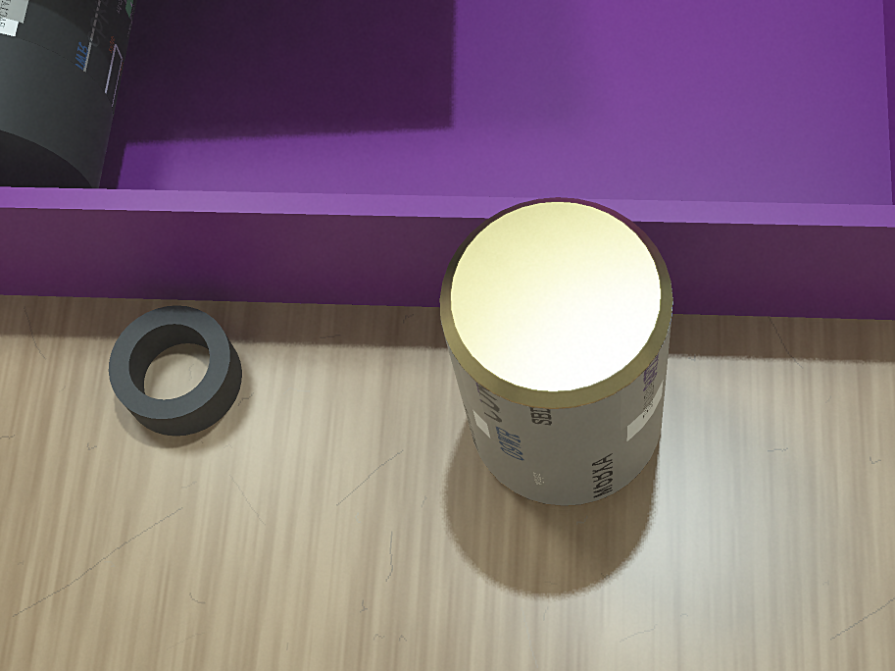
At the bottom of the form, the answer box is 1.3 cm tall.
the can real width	7 cm.
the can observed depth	43 cm.
